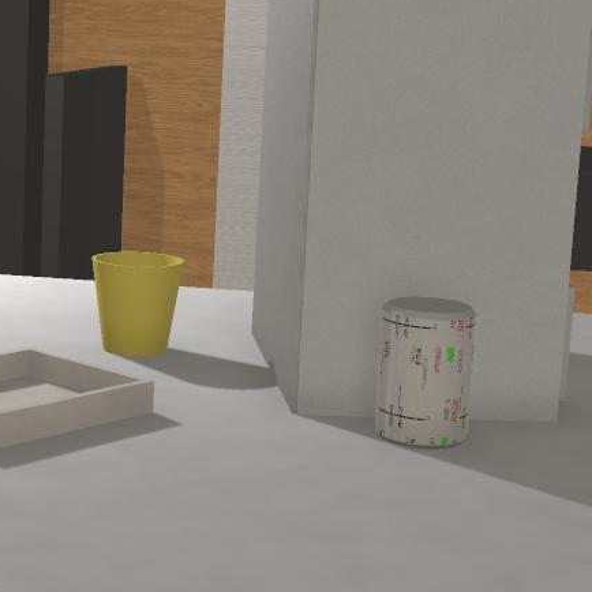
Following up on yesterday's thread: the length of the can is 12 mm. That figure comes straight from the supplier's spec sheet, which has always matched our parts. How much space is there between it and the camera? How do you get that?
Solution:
12 mm can't be right, so I'll go by the picture.
True span ≈ 12.1 cm
Edge pixels: (420, 448), (430, 298)
Span in the image = sqrt((430 - 420)^2 + (448 - 298)^2) = 150 px
Focal length ≈ 1470 px
Depth = focal length * true span / span in the image = 1470 * 12.1 / 150 = 118.6 cm
